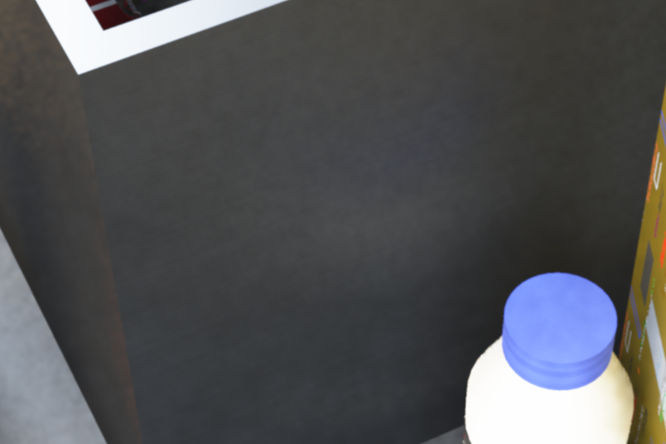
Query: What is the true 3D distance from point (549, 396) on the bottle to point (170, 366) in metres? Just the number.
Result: 0.105
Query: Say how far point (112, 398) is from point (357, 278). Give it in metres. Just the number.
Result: 0.09
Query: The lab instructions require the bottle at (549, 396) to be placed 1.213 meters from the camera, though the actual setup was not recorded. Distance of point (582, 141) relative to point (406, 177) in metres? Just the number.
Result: 0.059
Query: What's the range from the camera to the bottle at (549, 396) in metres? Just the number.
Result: 0.51
